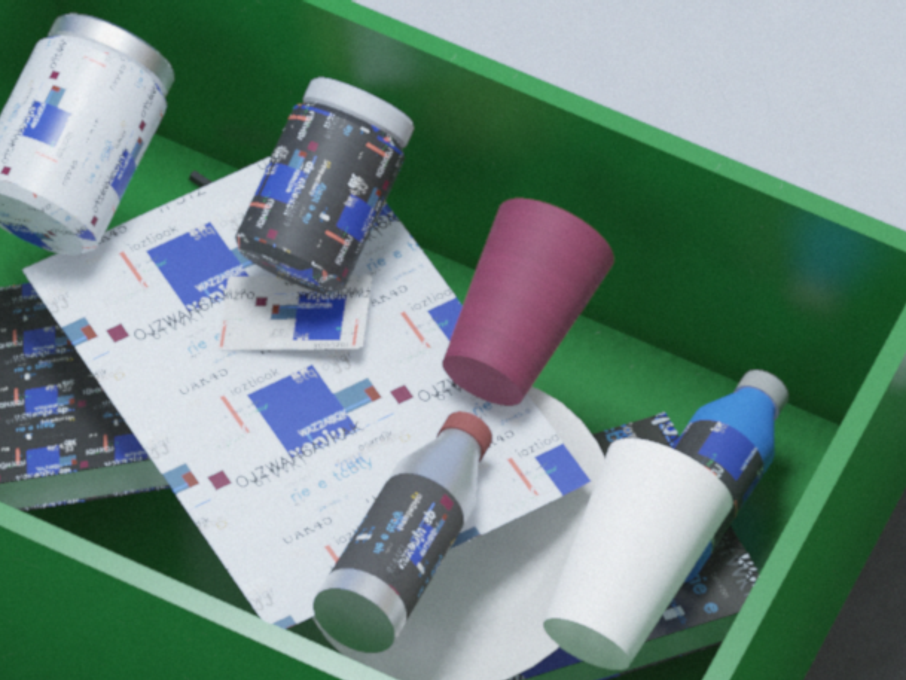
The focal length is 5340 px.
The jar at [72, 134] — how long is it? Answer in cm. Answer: 14 centimeters
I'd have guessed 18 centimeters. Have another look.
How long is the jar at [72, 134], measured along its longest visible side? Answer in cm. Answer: 14 centimeters
